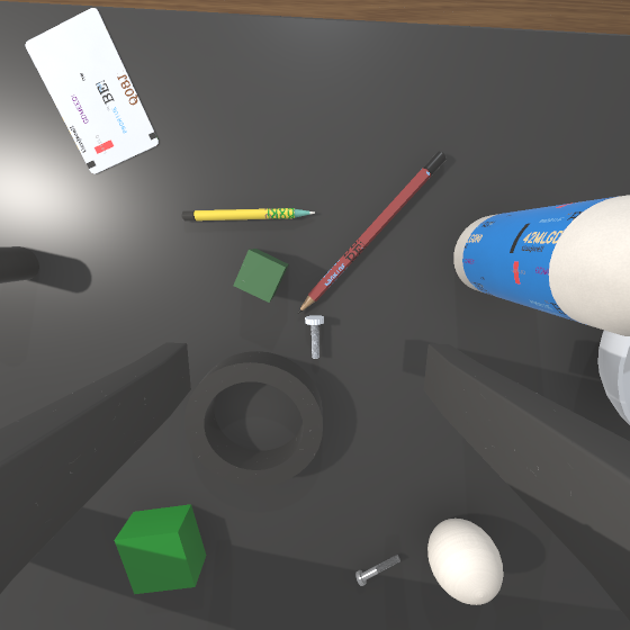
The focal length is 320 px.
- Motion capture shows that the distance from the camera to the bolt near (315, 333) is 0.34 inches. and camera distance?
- Roughly 9.4 inches. The 0.34 inches figure must have the wrong number or unit.
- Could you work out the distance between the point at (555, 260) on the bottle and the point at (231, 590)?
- 15.3 inches
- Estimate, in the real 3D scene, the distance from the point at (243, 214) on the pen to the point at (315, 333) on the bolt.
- 4 inches
